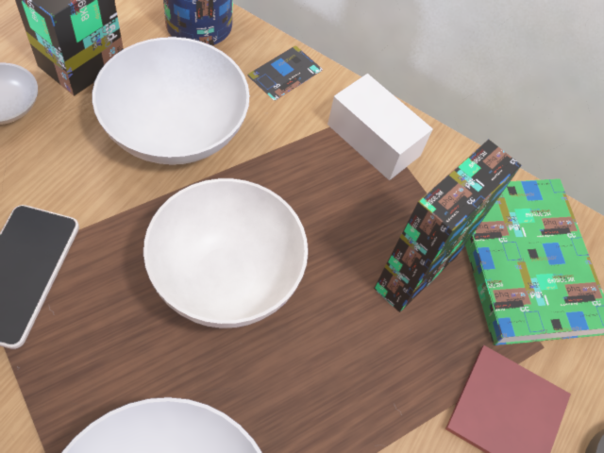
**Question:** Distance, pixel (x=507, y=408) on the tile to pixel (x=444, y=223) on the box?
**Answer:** Approximately 22.8 cm

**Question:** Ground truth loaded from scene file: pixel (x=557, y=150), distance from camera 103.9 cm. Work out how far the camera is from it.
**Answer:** 103.9 cm

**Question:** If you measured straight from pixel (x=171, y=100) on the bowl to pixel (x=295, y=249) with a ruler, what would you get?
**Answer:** Approximately 26.7 cm

